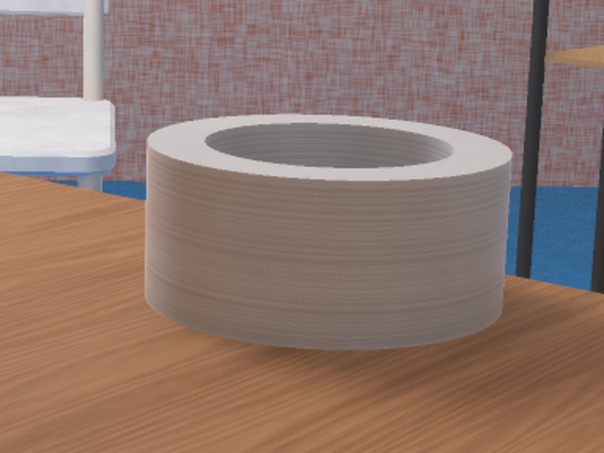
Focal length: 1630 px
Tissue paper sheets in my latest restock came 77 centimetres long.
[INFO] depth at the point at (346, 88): 402.7 centimetres
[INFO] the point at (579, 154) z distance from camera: 413.5 centimetres
